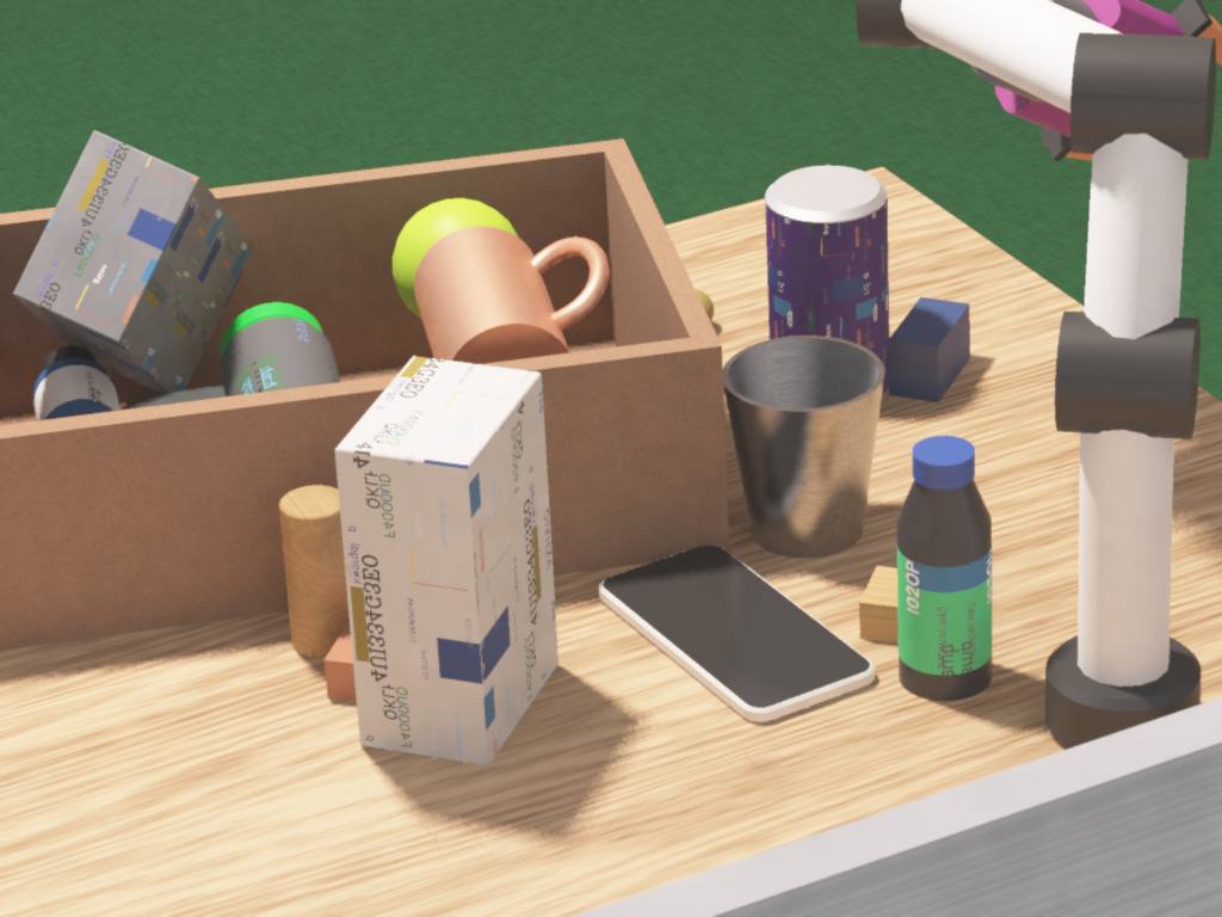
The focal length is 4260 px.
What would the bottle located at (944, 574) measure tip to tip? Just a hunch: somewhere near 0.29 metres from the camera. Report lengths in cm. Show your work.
Depth: about 205.4 cm
Endpoints: (943, 436), (943, 700)
Size in the image = 700 - 436 = 264 px
Actual size = depth * size in the image / focal length = 205.4 * 264 / 4260 = 12.7 cm
